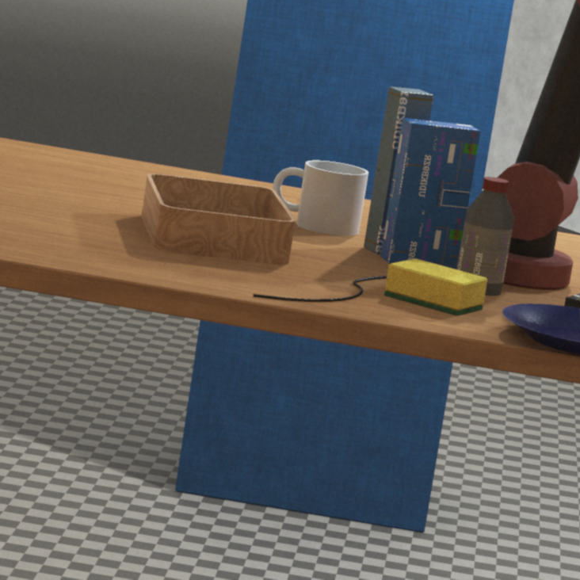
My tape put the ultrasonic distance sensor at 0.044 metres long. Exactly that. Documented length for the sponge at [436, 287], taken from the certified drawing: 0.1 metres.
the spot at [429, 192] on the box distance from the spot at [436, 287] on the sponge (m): 0.2
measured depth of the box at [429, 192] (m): 2.6
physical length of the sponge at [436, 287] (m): 0.1
